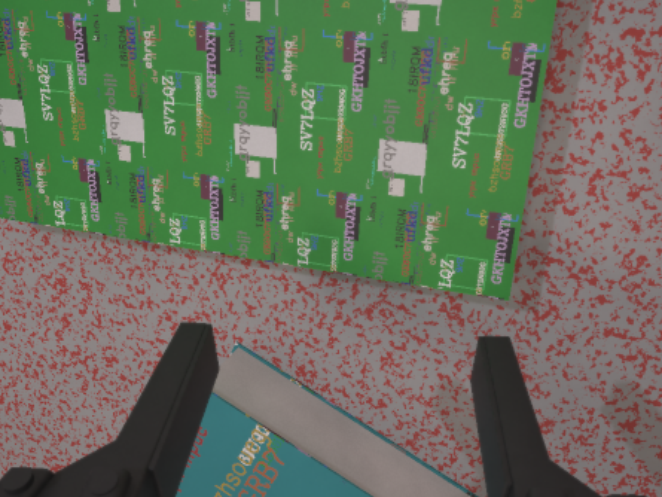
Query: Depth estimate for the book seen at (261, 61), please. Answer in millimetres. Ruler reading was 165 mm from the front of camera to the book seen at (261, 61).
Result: 165 mm
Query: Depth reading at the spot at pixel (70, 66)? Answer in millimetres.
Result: 186 mm
